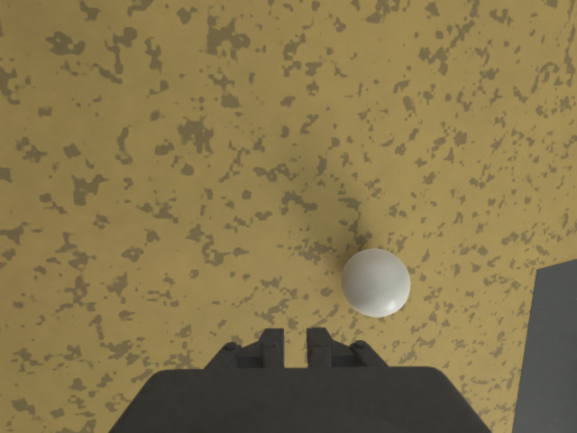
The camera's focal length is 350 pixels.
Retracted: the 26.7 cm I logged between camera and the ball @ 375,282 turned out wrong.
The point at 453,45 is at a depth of 21.4 cm.
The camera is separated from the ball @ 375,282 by 20 cm.
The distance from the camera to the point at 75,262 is 18.6 cm.
